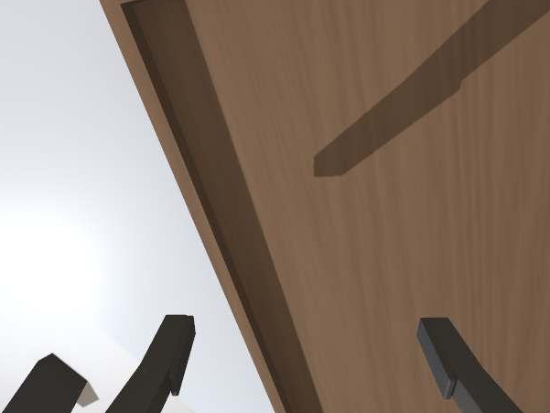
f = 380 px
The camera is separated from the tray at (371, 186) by 6.6 inches.
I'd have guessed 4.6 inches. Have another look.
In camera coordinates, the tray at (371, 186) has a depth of 6.6 inches.
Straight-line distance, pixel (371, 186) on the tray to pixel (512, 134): 2.4 inches.
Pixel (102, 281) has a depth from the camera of 7.7 inches.
